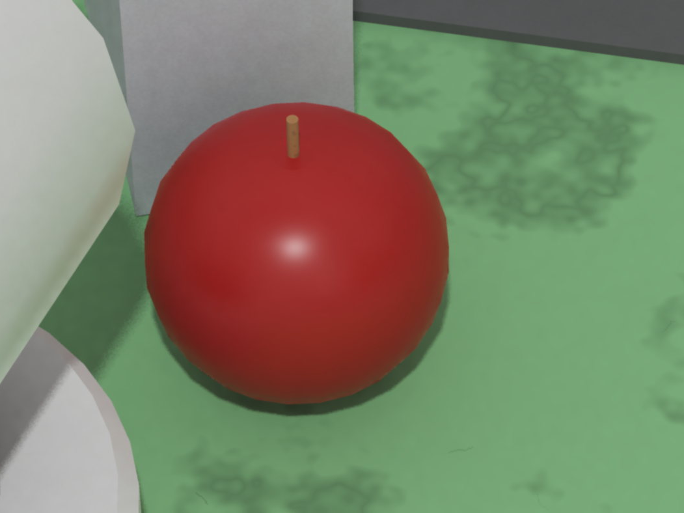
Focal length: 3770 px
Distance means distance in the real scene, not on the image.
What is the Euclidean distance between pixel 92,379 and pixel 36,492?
3.4 cm

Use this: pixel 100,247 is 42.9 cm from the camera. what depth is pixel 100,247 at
42.9 cm

